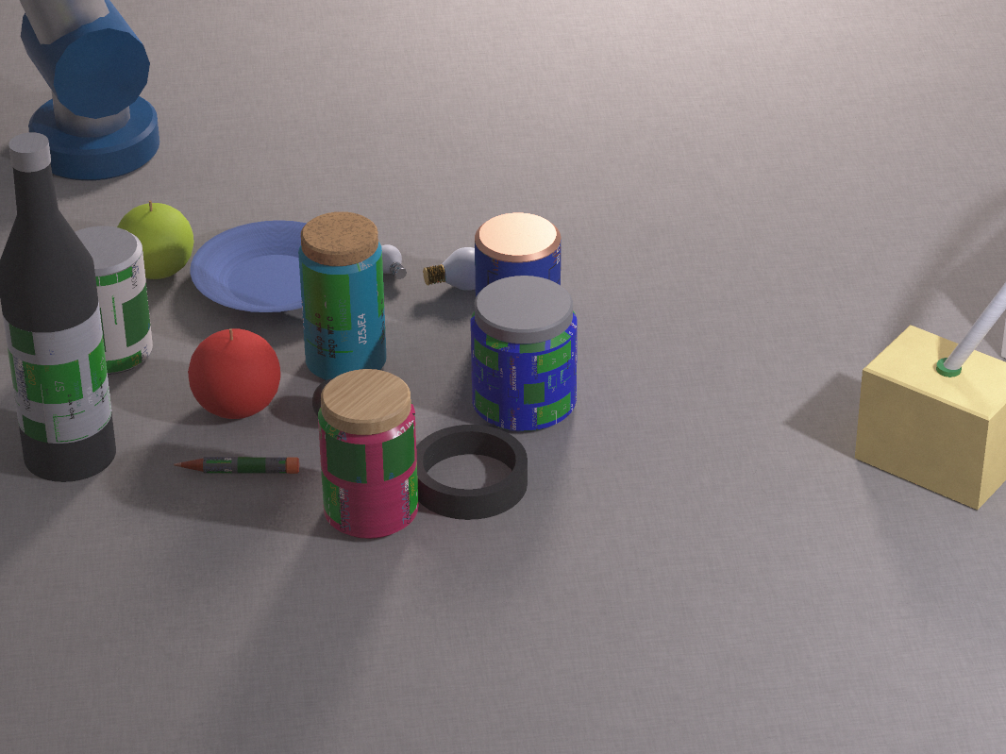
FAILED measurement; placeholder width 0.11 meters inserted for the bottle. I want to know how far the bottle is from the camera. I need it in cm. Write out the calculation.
True size ≈ 7.5 cm
Edge pixels: (2, 313), (97, 300)
Apparent size = √((97 − 2)² + (313 − 300)²) = 96 px
Focal length ≈ 2680 px
Depth = focal length × true size ÷ apparent size = 2680 × 7.5 ÷ 96 = 209.4 cm
